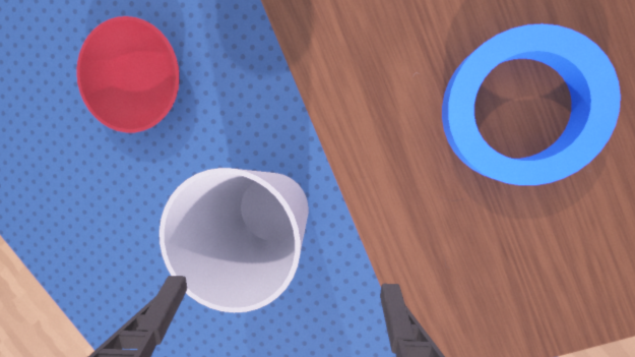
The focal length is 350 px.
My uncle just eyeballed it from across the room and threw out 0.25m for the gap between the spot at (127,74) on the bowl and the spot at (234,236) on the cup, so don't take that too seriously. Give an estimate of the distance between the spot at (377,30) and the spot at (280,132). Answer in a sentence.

Taking depth into account, the spot at (377,30) and the spot at (280,132) are 0.114m apart.

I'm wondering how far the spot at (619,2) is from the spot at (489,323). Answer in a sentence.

The vector from the spot at (489,323) to the spot at (619,2) has a length of 0.261m.

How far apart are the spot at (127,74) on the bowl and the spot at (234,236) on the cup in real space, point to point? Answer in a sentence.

Measured in 3D, the distance from the spot at (127,74) on the bowl to the spot at (234,236) on the cup is 0.175m.

